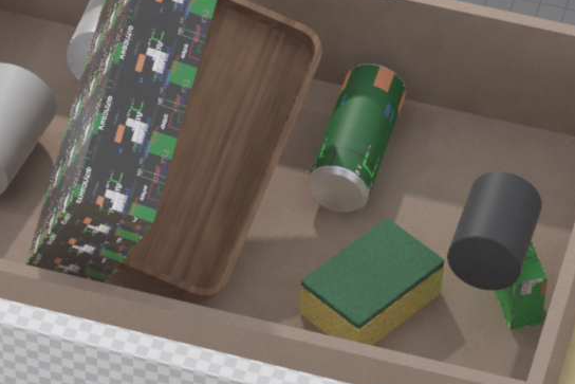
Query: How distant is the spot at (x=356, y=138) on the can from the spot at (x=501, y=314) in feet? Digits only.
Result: 0.6
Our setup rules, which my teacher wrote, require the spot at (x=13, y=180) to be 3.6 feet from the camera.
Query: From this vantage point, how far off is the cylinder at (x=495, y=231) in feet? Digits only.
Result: 8.8
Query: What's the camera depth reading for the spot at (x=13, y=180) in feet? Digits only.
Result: 9.4
